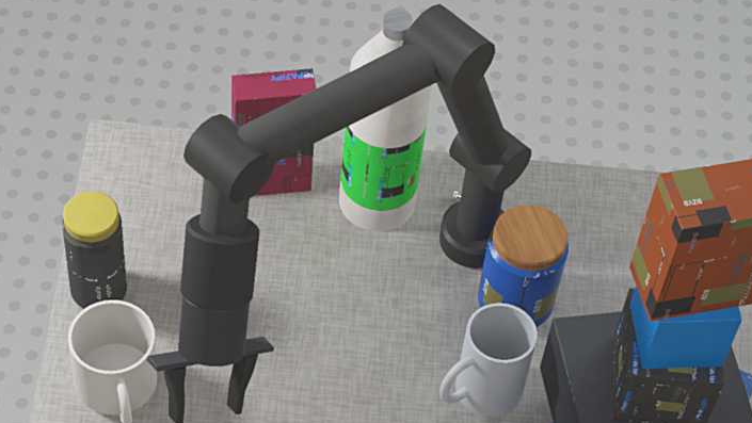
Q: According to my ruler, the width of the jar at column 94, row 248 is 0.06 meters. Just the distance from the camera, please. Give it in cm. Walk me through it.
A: Real span ≈ 6.0 cm (your figure)
Opposite edges: (65, 252), (123, 245)
Span in the image = sqrt((123 - 65)^2 + (252 - 245)^2) = 58 px
Focal length ≈ 1880 px
Depth = focal length * real span / span in the image = 1880 * 6.0 / 58 = 194.5 cm
